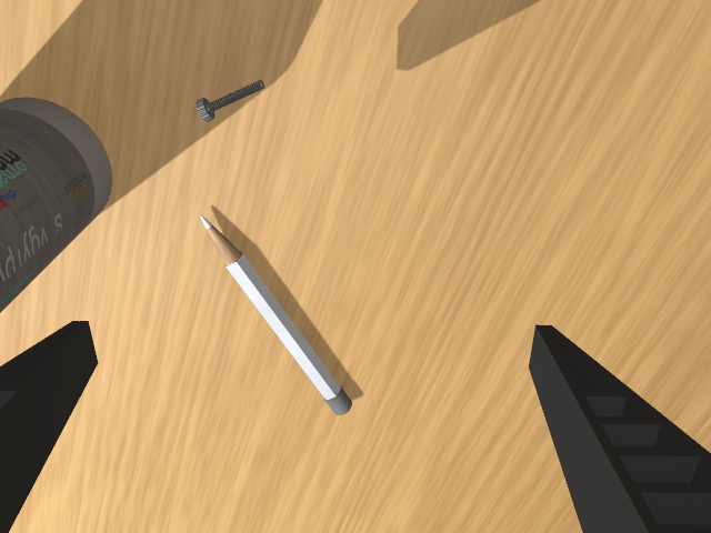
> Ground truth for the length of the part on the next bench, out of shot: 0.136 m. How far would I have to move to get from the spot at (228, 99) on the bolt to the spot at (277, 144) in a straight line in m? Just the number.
0.021
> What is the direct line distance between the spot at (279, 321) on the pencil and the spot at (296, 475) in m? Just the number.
0.087
